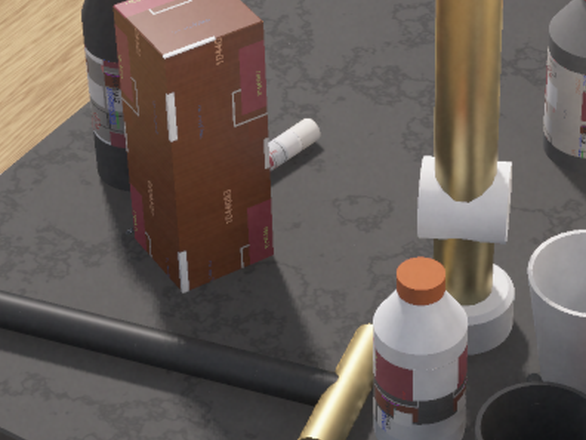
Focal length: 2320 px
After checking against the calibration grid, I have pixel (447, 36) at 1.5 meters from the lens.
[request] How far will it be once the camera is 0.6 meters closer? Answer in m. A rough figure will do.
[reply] 0.9 meters
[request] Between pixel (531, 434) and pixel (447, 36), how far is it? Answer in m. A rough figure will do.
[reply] 0.3 meters
